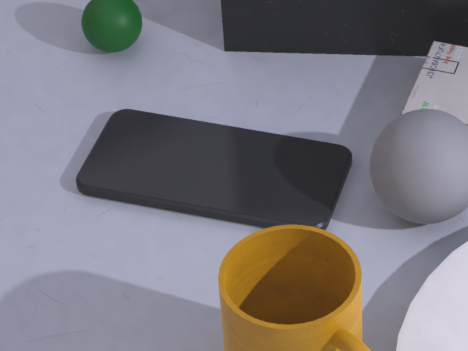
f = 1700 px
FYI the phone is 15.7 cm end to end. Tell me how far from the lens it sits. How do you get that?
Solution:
Physical size = 15.7 cm (from the question)
Edge pixels: (91, 150), (340, 192)
Size in pixels = √((340 − 91)² + (192 − 150)²) = 253 px
Distance = focal length × physical size ÷ size in pixels = 1700 × 15.7 ÷ 253 = 105.5 cm
